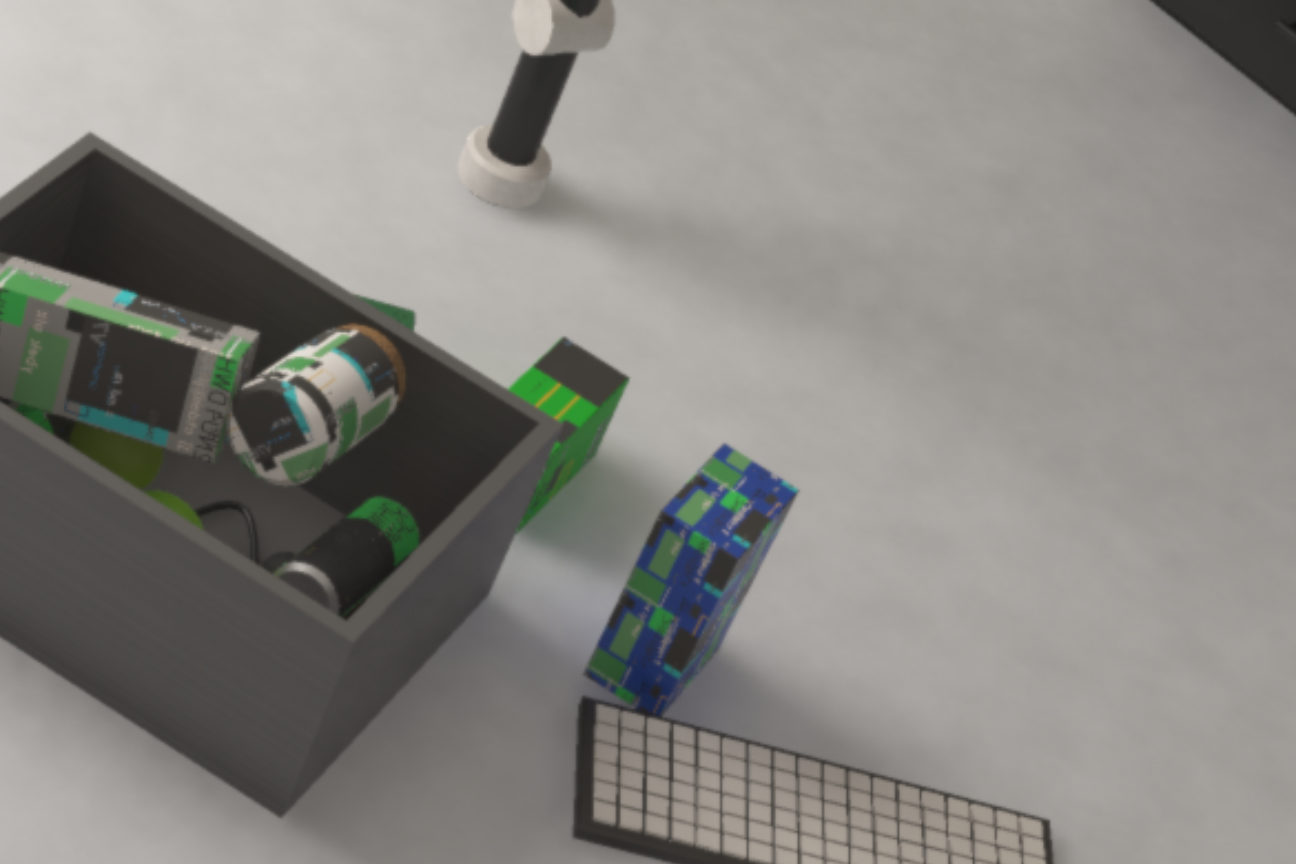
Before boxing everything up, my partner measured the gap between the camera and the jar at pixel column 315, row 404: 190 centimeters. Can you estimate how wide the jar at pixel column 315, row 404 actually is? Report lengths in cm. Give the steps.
Depth ≈ 190.0 cm (from the question)
Edge pixels: (283, 359), (349, 446)
Apparent span = √((349 − 283)² + (446 − 359)²) = 109 px
Focal length ≈ 3550 px
True span = depth × apparent span ÷ focal length = 190.0 × 109 ÷ 3550 = 5.8 cm
